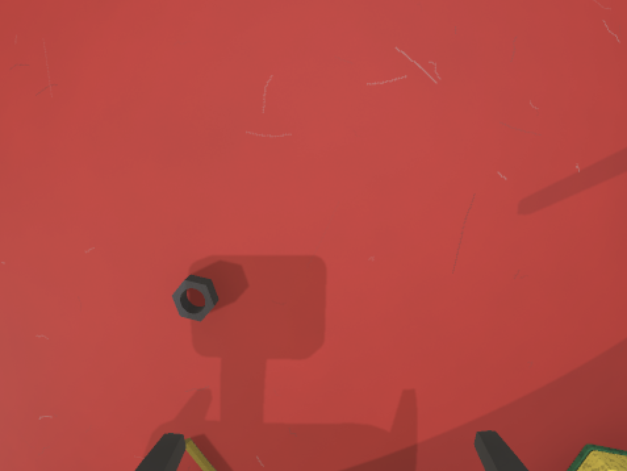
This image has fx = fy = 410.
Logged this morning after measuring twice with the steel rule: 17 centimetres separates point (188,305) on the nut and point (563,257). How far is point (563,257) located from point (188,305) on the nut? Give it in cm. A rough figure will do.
17 centimetres
